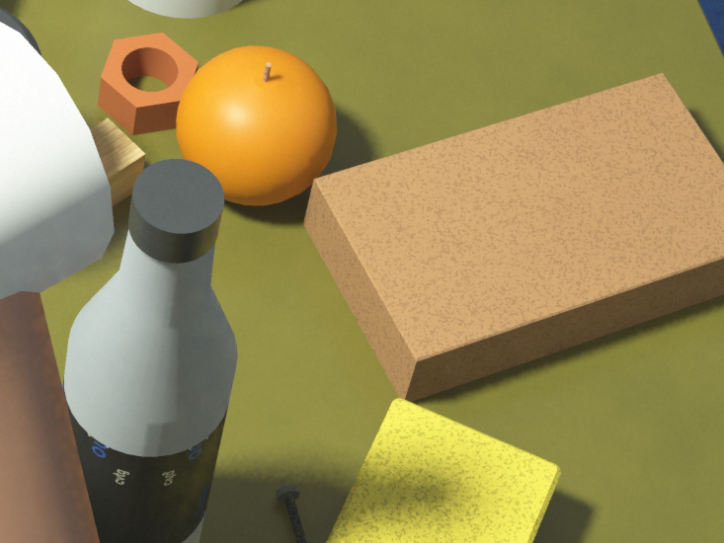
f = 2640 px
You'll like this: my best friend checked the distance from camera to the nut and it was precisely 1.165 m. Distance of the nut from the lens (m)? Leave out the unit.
1.165
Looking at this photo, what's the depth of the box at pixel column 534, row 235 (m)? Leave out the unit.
1.103
